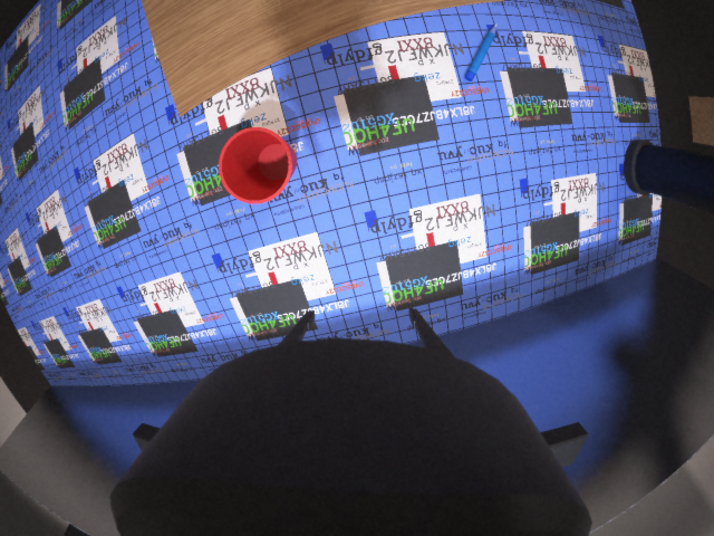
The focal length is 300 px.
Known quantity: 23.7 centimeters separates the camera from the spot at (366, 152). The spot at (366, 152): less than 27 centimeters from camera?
yes
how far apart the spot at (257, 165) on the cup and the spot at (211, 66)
10.6 centimeters
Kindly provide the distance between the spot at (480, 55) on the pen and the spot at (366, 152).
13.6 centimeters
